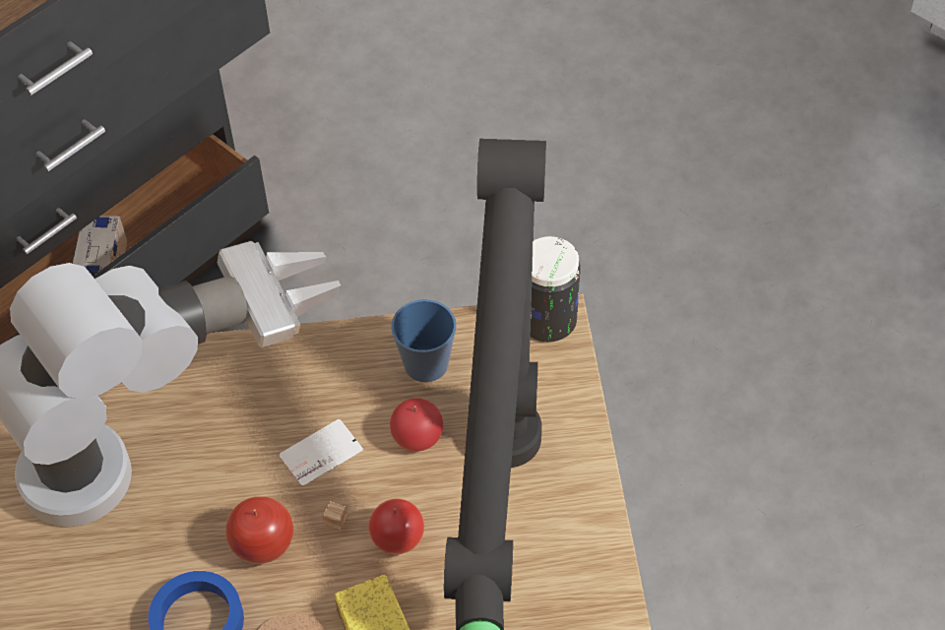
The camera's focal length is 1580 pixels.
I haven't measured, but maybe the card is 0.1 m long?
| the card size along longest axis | 0.08 m. |
